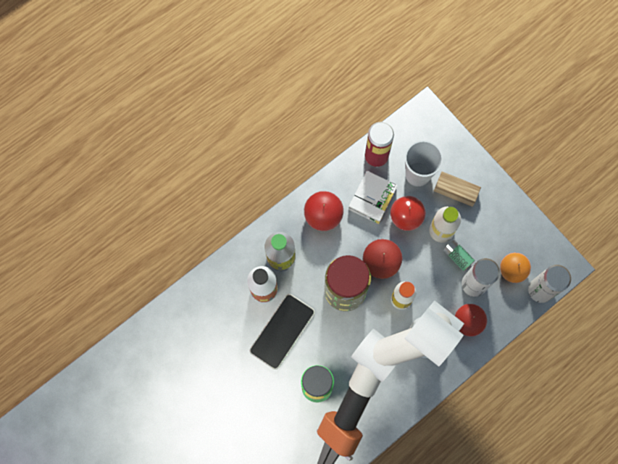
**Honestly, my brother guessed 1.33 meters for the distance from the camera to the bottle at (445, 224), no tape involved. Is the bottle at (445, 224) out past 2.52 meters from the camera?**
no

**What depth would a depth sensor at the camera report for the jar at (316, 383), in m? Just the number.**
1.61

